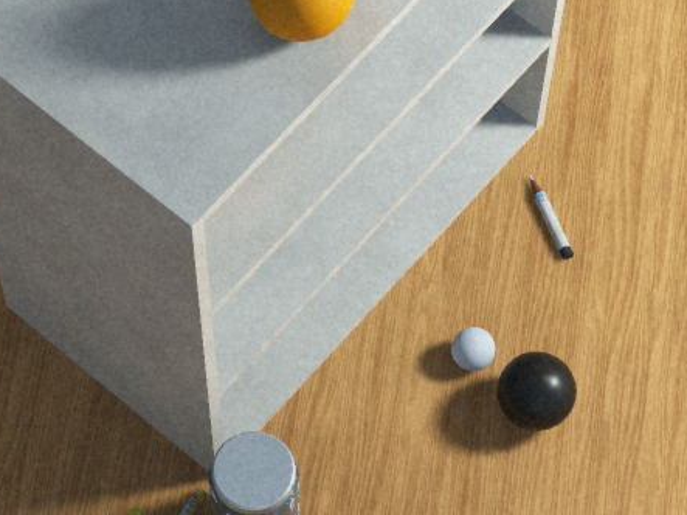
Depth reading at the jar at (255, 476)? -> 2.08m.
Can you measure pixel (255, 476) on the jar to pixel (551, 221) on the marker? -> Roughly 0.42m in a straight line.
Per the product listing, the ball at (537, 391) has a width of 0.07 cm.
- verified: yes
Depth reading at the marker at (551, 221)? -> Its depth is about 2.33m.
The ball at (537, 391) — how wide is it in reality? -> Roughly 0.07m. The 0.07 cm figure must have the wrong number or unit.
